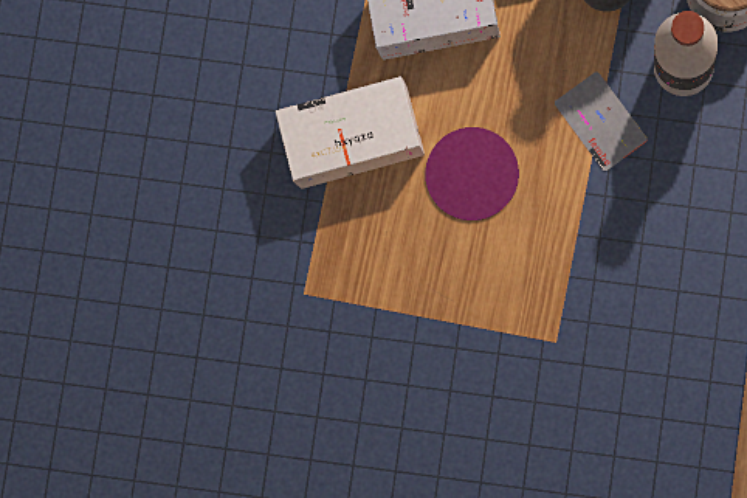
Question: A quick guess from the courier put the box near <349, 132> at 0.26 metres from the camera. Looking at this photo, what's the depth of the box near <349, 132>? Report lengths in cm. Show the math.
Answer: Physical span ~ 7.8 cm
Opposite edges: (338, 93), (360, 171)
Apparent span = sqrt((360 - 338)**2 + (171 - 93)**2) = 81 px
Focal length ~ 2880 px
Depth = focal length * physical span / apparent span = 2880 * 7.8 / 81 = 277.3 cm
